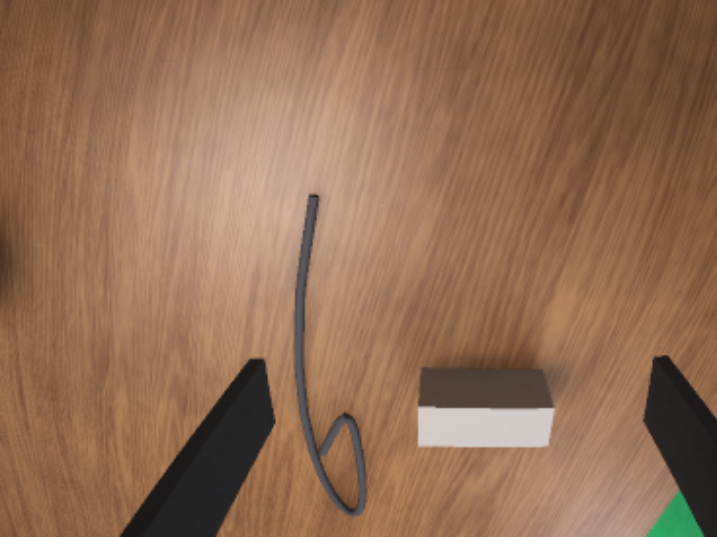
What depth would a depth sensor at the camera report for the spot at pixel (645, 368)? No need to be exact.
about 0.29 metres
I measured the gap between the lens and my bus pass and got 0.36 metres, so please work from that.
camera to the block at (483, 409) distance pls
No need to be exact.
about 0.27 metres
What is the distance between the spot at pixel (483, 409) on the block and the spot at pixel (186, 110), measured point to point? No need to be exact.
about 0.23 metres
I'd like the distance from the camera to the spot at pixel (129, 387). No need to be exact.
about 0.36 metres
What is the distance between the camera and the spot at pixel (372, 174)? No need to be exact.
about 0.28 metres
